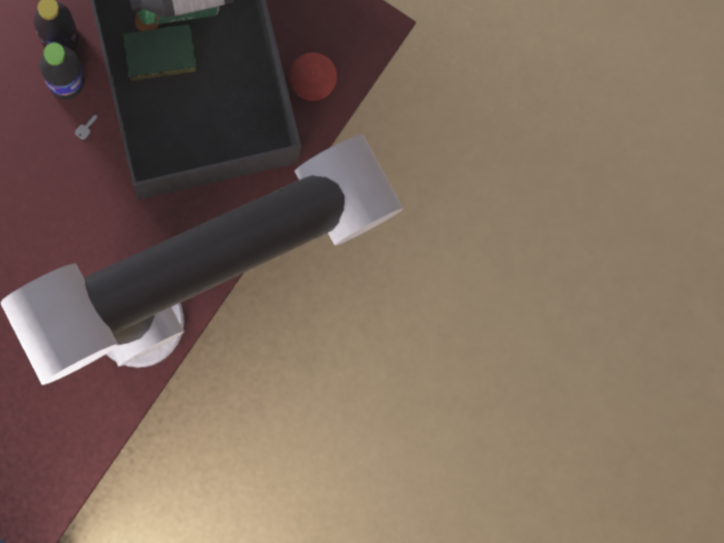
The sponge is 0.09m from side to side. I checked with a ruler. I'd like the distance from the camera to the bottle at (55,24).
3.85m
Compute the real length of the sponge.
0.13m
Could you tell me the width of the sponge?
0.09m
